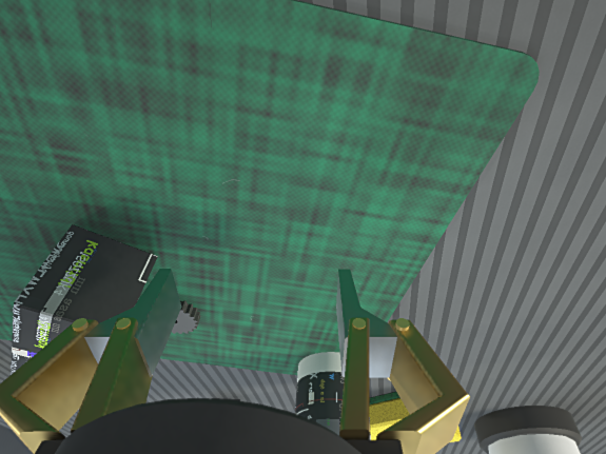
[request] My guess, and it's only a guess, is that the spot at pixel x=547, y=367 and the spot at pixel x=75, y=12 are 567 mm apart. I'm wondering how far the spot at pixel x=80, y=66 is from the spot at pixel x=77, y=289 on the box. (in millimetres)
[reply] 99 mm
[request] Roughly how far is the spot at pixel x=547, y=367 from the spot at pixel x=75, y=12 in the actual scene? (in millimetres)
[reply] 353 mm
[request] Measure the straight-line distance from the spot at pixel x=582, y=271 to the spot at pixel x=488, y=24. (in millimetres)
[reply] 153 mm
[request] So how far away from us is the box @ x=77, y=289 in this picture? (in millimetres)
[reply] 173 mm
